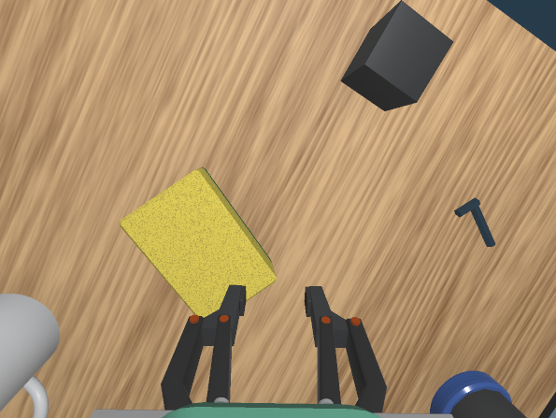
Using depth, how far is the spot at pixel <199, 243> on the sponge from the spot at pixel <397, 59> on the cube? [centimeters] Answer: Looks like 20.1 cm.
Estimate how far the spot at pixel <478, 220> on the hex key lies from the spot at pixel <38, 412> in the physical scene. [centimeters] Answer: Roughly 43.5 cm in a straight line.
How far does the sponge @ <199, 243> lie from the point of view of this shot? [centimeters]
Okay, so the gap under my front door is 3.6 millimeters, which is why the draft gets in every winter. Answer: It's about 22.4 cm away.
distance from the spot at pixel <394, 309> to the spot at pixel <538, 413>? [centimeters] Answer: 25.8 cm or so.
